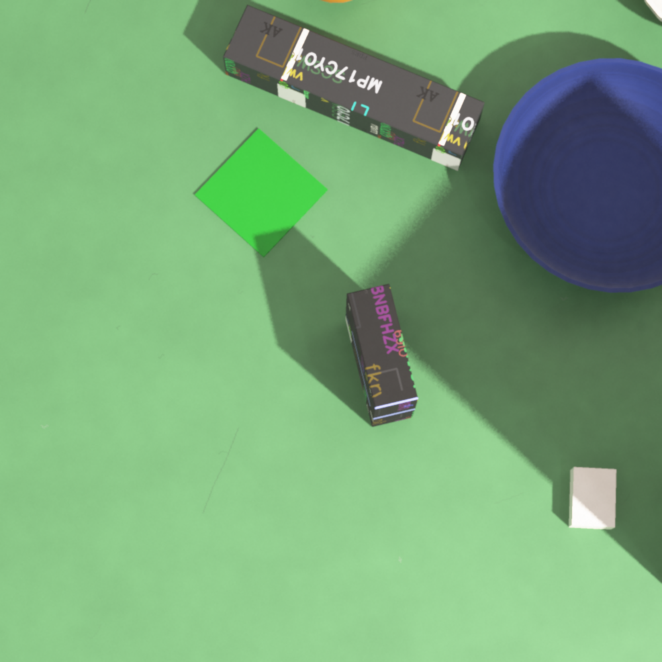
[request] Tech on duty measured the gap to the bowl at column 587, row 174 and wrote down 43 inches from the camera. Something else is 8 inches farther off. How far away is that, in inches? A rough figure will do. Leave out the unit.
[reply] 51
